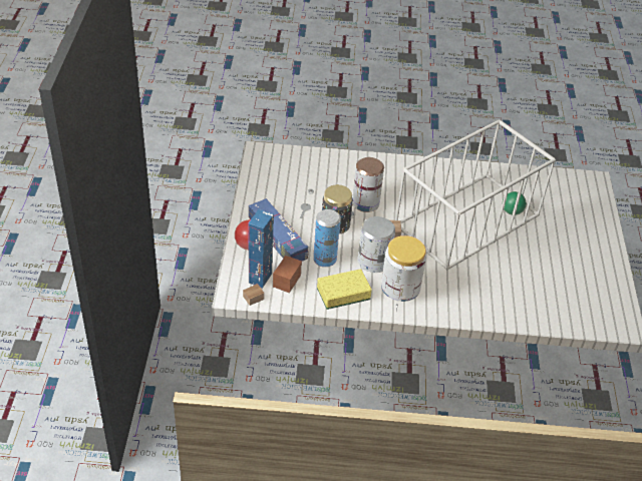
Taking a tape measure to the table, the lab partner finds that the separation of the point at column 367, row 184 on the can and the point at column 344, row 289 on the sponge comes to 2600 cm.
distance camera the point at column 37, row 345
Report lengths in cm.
The point at column 37, row 345 sits about 277 cm away.
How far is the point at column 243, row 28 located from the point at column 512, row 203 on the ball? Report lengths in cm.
~210 cm
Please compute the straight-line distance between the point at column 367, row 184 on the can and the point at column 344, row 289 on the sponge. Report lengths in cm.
About 28 cm, going by the photo. Is 2600 cm a typo?
